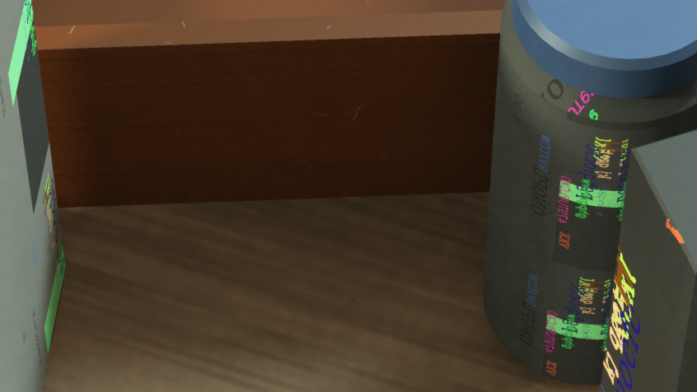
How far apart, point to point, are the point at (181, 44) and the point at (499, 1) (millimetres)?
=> About 138 mm
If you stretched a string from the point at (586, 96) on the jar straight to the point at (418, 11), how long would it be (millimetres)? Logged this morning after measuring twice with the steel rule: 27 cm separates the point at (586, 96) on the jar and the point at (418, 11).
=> 270 mm
